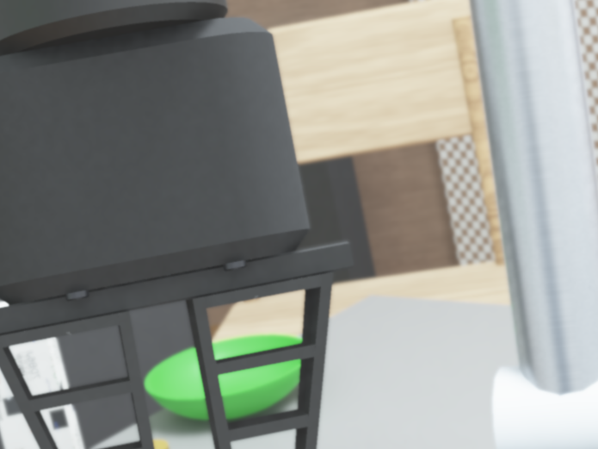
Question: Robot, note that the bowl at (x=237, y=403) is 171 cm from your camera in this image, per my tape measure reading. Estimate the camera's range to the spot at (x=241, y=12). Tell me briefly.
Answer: The camera is 480 cm from the spot at (x=241, y=12).

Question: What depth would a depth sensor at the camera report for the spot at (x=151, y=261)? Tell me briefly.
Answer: 44 cm from the camera.

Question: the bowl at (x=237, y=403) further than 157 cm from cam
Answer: Yes.

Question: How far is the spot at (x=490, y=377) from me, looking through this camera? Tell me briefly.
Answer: That's 173 cm.

